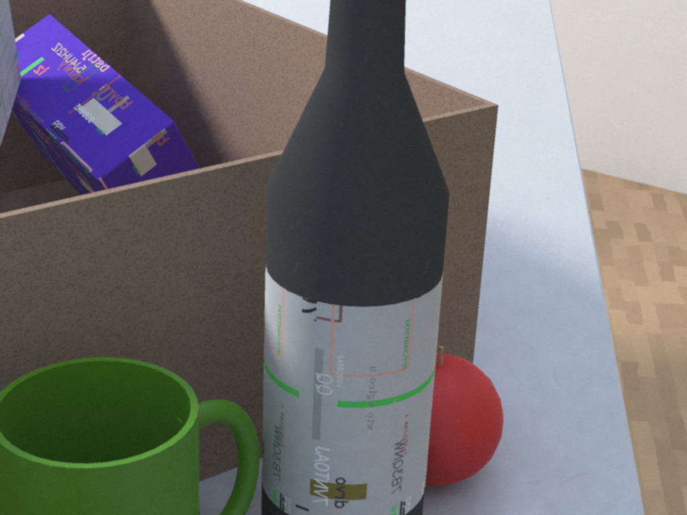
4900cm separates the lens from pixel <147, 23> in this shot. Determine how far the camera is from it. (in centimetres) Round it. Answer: That 4900cm doesn't fit this picture. I'd estimate 98cm.
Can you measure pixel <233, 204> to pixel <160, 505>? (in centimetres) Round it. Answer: 16cm
